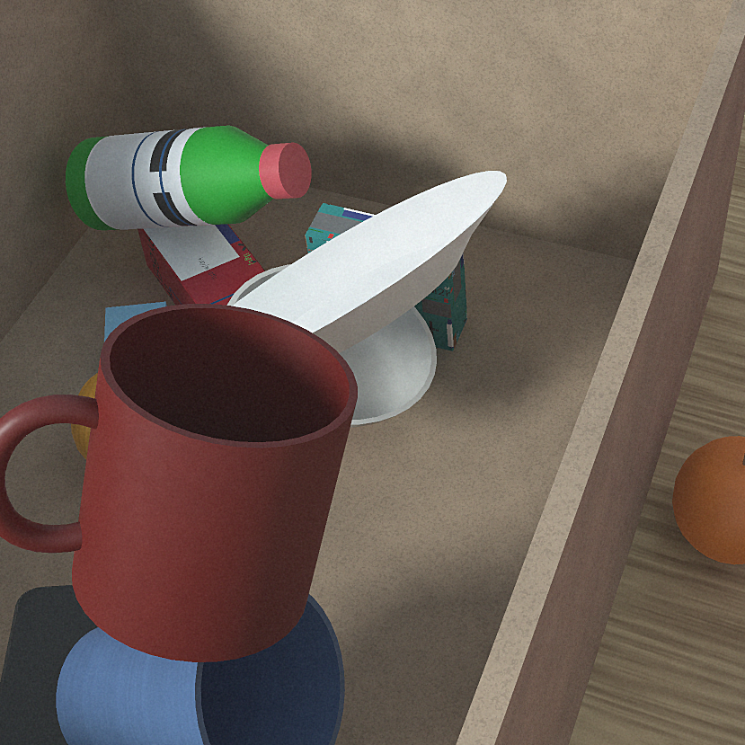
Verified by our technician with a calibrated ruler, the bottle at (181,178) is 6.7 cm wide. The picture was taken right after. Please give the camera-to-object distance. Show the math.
Real size ≈ 6.7 cm (as stated)
Edges: (185, 130), (191, 226)
Size in pixels = √((191 - 185)² + (226 - 130)²) = 96 px
Focal length ≈ 1400 px
Depth = focal length · real size / size in pixels = 1400 · 6.7 / 96 = 97.7 cm
